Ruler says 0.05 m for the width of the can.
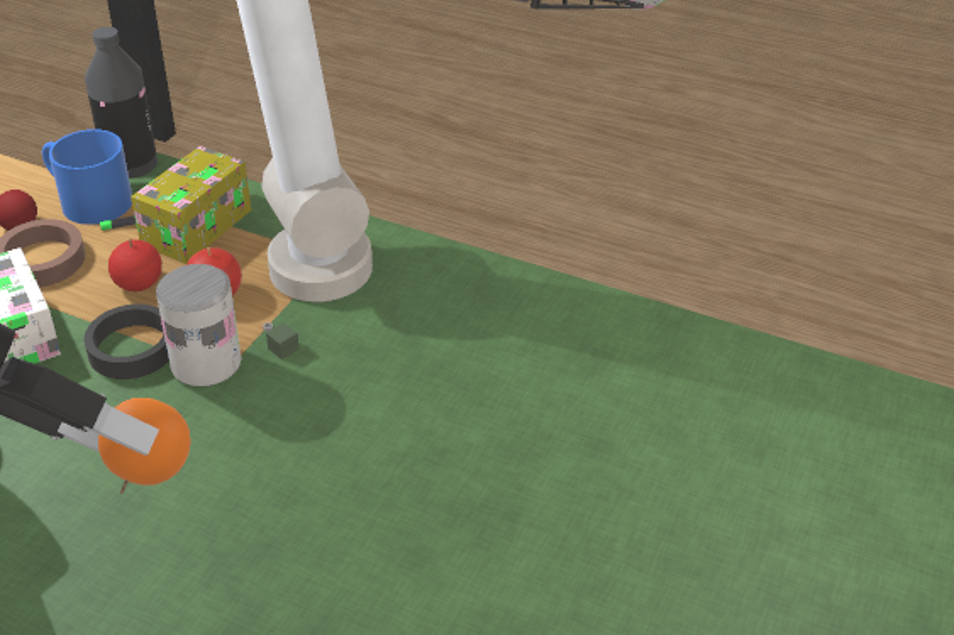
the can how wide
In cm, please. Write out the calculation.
Real size = 5.0 cm, as given
So the width is 5.0 cm.
